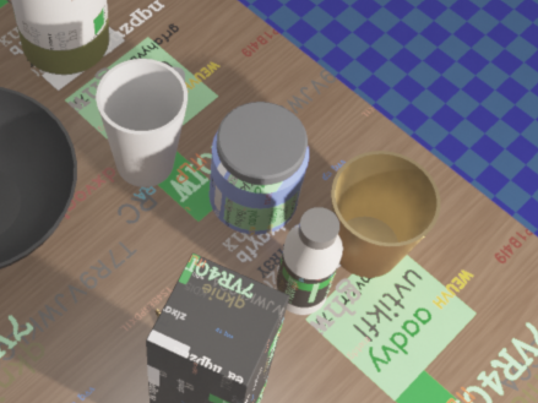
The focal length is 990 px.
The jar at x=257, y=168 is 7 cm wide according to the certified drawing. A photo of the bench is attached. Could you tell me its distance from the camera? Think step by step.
True size = 7.0 cm, as given
Endpoints: (211, 164), (305, 171)
Size in the image = √((305 − 211)² + (171 − 164)²) = 94 px
Depth = focal length × true size ÷ size in the image = 990 × 7.0 ÷ 94 = 73.7 cm
